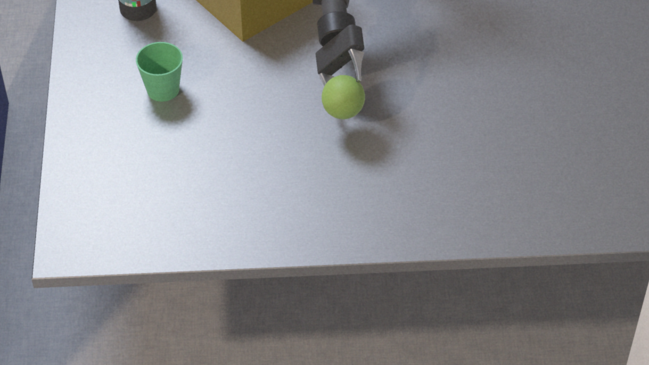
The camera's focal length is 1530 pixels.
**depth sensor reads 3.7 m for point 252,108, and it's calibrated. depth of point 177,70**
3.65 m

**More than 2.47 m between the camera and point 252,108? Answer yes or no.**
yes

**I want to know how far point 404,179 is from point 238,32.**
0.61 m

